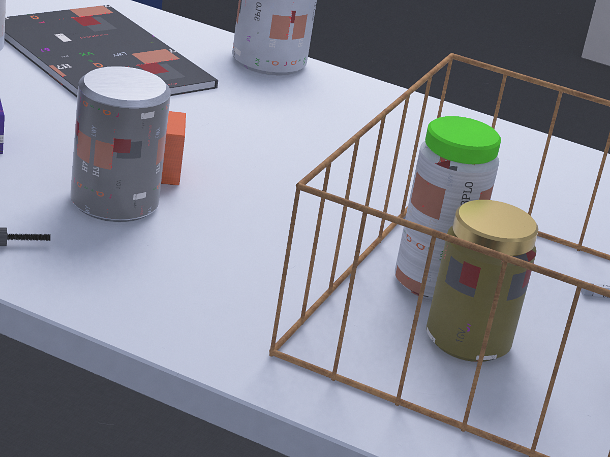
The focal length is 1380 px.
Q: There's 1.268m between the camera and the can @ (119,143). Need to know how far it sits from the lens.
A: 1.268m from the camera.
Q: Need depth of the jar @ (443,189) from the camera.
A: It's 1.213m away.
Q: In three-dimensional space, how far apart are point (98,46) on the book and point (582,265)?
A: It comes to 0.645m.
